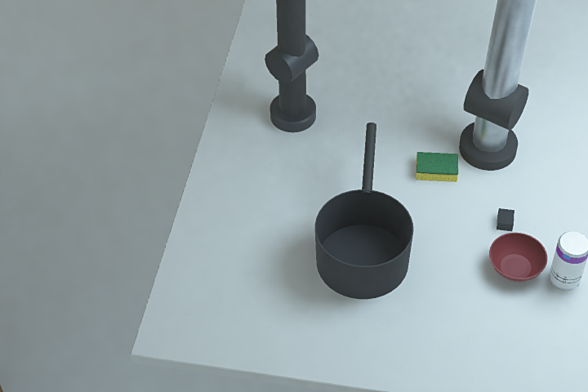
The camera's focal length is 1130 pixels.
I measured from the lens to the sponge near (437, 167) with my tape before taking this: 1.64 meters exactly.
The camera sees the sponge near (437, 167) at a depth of 1.64 meters.
